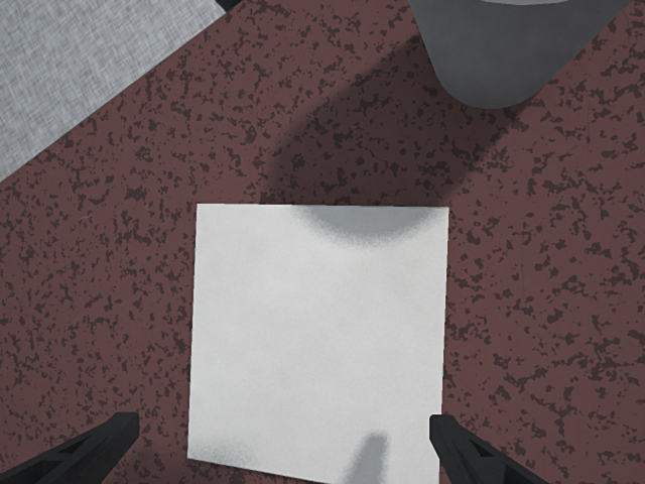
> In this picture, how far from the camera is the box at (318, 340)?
approximately 7.6 inches
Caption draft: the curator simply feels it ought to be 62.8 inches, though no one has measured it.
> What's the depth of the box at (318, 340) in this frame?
approximately 7.6 inches
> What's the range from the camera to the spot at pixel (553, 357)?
approximately 7.6 inches
